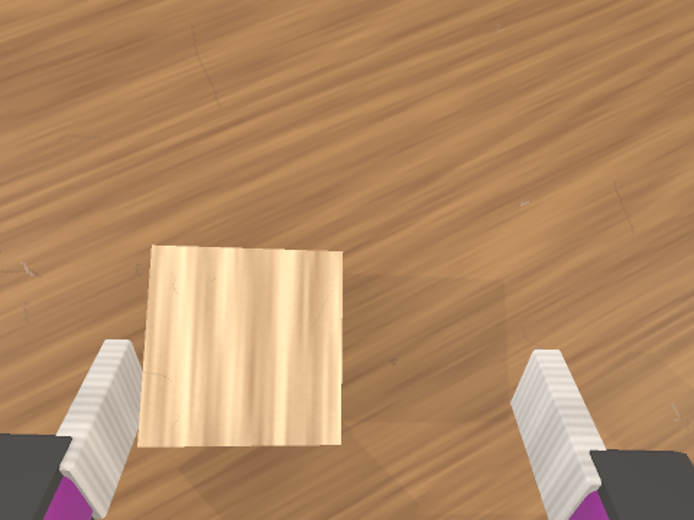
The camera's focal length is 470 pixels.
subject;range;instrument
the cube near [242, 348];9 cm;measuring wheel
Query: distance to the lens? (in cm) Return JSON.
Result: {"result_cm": 9}
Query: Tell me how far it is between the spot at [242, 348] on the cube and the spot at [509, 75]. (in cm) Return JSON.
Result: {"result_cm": 12}
